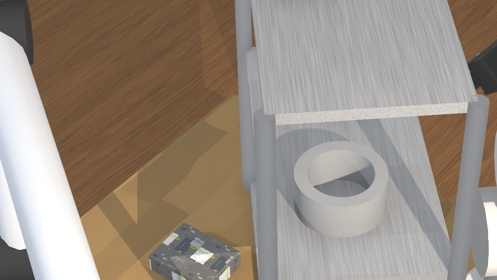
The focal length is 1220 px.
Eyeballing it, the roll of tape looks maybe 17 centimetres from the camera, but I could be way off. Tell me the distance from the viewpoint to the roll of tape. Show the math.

Physical size ≈ 10.3 cm
Endpoints: (293, 189), (387, 189)
Size in pixels = 387 - 293 = 94 px
Depth = focal length · physical size / size in pixels = 1220 · 10.3 / 94 = 133.7 cm
